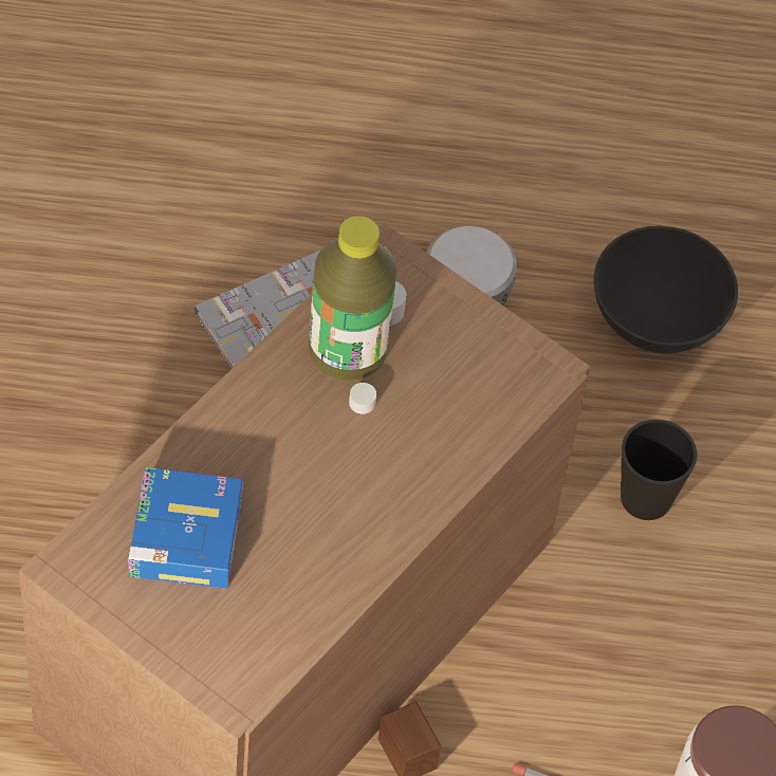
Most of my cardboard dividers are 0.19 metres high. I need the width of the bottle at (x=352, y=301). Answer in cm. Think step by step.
Distance ≈ 209.3 cm
Edge pixels: (312, 294), (392, 301)
Size in pixels = √((392 - 312)² + (301 - 294)²) = 80 px
Focal length ≈ 2730 px
Real size = distance × size in pixels / focal length = 209.3 × 80 / 2730 = 6.1 cm
